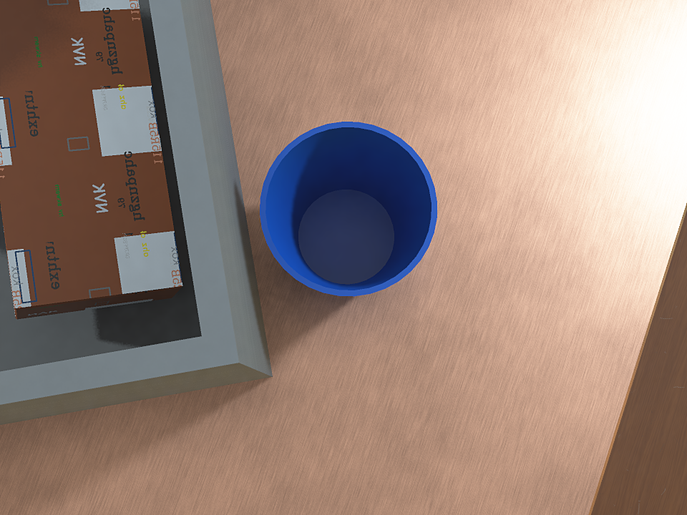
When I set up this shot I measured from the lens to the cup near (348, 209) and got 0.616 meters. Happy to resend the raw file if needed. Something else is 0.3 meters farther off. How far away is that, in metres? 0.916 meters
